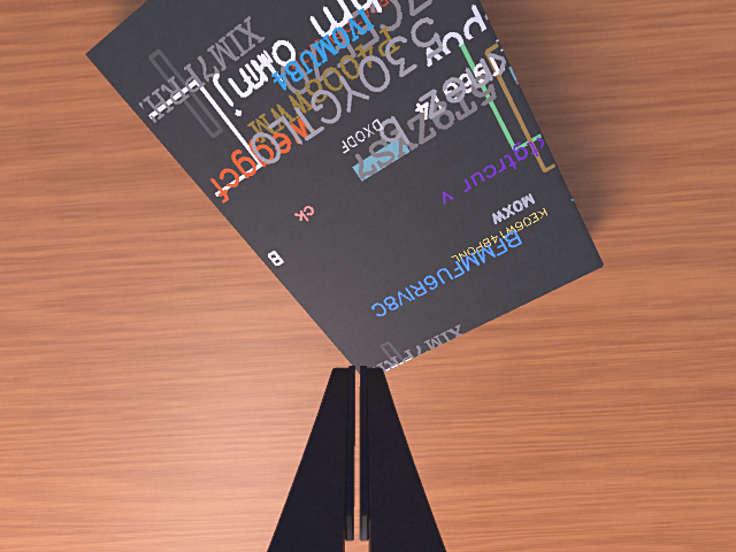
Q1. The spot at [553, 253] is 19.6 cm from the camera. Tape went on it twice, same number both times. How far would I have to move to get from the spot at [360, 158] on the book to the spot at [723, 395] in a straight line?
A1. Straight line: 22.7 cm.

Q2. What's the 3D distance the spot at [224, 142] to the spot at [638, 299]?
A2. Straight line: 19 cm.

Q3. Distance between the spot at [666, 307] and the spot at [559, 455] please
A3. 10.5 cm

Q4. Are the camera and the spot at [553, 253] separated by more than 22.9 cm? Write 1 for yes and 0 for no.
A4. 0

